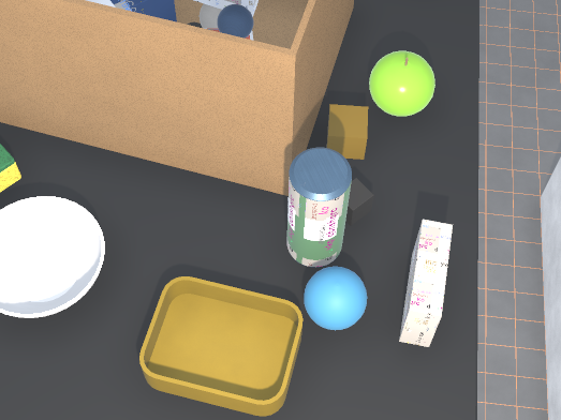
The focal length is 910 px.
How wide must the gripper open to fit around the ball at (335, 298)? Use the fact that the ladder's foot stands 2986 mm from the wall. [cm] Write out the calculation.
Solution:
Distance from the camera ≈ 79.6 cm
Edges: (304, 298), (366, 298)
Size in the image = 366 - 304 = 62 px
Real size = distance from the camera · size in the image / focal length = 79.6 · 62 / 910 = 5.4 cm
